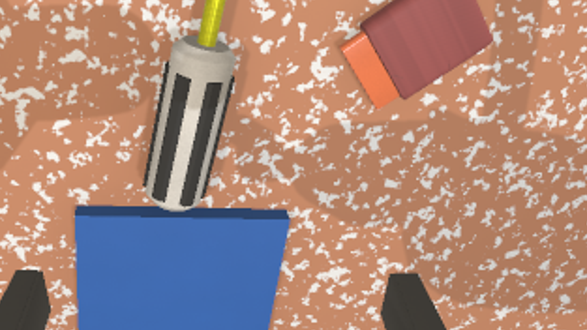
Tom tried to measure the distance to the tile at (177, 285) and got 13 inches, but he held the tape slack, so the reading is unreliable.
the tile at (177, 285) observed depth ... 10.5 inches.
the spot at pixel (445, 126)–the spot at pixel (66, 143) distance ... 6.3 inches.
